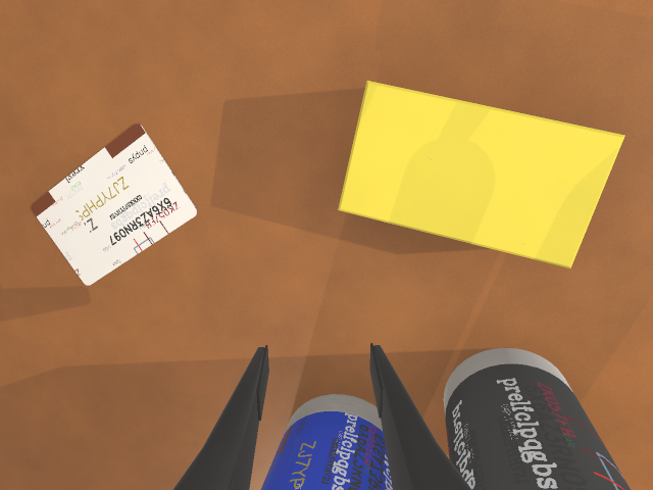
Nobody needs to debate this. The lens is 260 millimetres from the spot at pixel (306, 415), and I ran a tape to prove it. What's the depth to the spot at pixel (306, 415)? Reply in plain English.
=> That's 260 millimetres.
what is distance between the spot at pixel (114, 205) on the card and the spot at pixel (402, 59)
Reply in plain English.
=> Straight line: 186 millimetres.
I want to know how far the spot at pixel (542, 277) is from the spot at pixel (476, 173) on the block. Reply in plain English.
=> Straight line: 81 millimetres.
